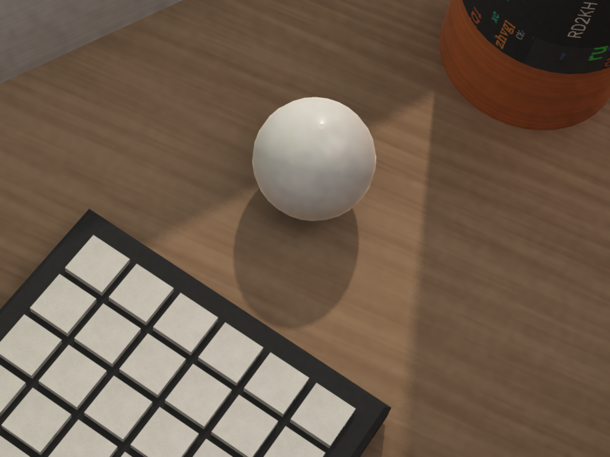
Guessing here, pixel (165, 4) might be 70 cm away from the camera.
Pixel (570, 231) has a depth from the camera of 50.1 cm.
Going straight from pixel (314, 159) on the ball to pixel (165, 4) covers 11.6 cm.
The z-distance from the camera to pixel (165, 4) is 52.7 cm.
